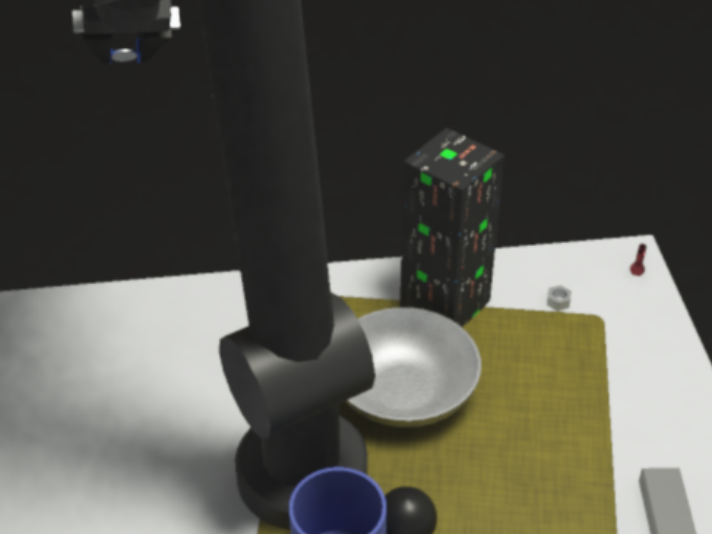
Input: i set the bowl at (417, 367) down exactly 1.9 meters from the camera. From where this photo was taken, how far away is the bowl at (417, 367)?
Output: 1.9 meters.
